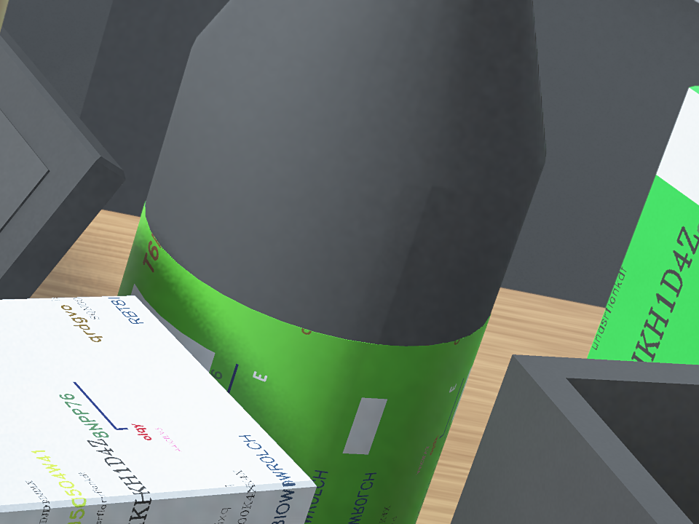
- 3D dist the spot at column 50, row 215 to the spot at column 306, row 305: 2.5 inches
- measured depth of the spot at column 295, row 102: 21.6 inches
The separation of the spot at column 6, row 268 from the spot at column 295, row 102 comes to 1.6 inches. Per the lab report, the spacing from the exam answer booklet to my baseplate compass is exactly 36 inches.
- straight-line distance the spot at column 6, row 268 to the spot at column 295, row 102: 1.6 inches
